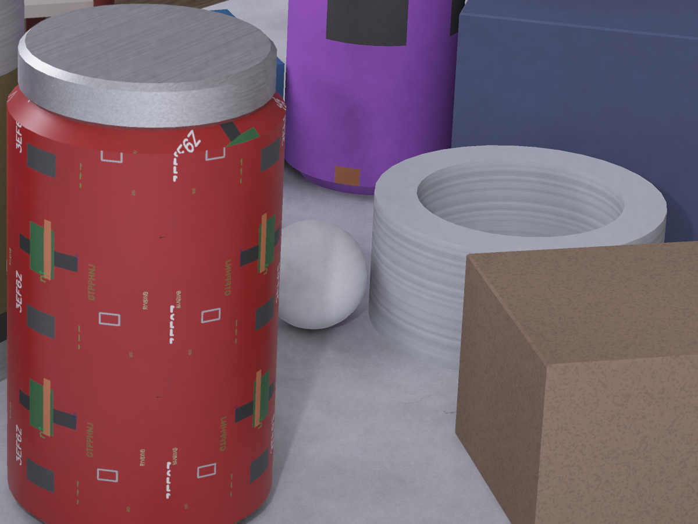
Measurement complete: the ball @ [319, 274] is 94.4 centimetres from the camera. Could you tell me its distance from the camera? 94.4 centimetres
